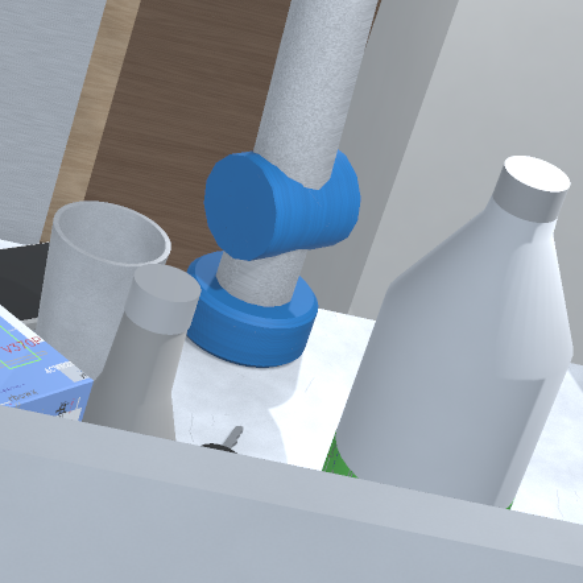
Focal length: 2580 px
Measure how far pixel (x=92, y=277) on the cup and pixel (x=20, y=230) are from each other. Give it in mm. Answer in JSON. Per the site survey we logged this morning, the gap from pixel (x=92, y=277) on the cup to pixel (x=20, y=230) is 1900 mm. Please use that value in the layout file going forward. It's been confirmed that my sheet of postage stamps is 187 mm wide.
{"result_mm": 1900}
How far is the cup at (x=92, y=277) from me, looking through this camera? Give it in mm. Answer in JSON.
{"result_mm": 1391}
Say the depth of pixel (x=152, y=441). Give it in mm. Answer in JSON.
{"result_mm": 689}
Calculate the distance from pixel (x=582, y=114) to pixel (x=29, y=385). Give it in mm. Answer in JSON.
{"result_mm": 1333}
